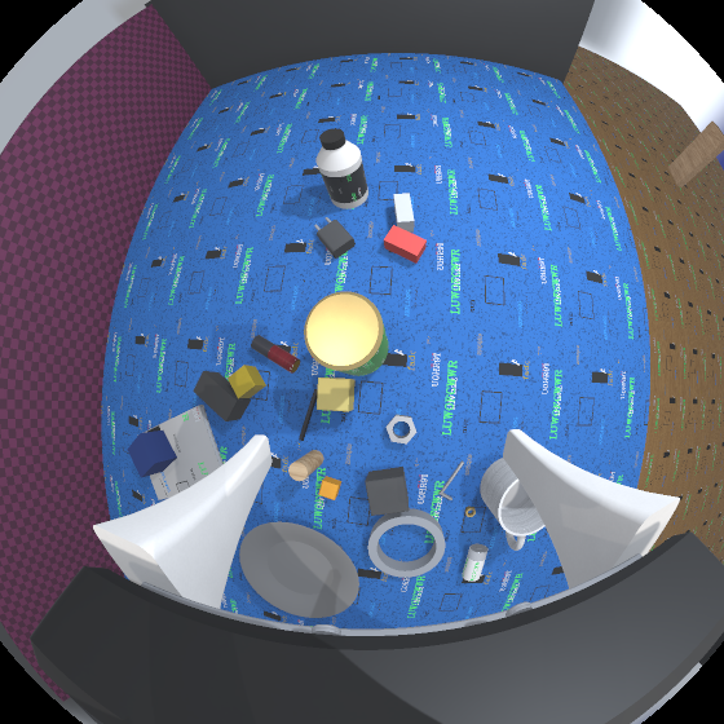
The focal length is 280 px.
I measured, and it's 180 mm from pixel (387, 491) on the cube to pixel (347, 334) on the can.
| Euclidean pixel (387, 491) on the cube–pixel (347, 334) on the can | 180 mm |
